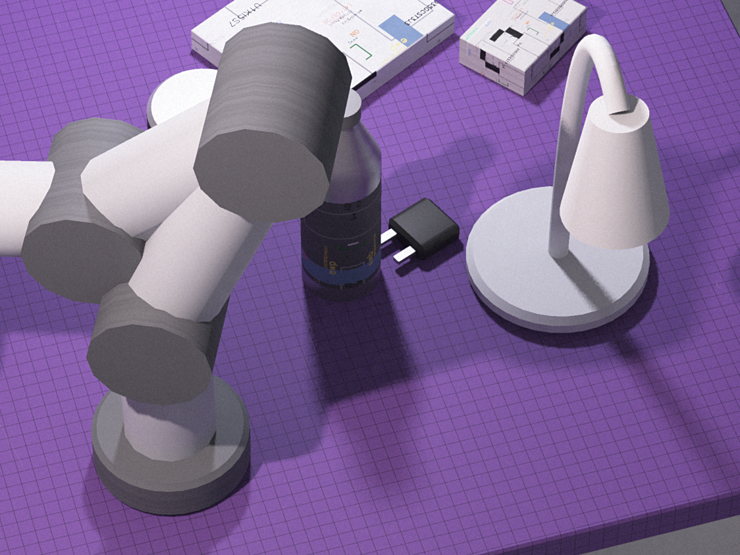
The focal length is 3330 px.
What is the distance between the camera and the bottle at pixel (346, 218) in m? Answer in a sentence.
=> I'd estimate 2.38 m.
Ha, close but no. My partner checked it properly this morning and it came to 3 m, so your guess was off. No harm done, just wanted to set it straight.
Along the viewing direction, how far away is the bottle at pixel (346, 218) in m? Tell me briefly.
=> 3 m, as you mentioned.
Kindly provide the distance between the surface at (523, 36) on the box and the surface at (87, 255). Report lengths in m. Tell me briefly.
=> Straight line: 0.66 m.
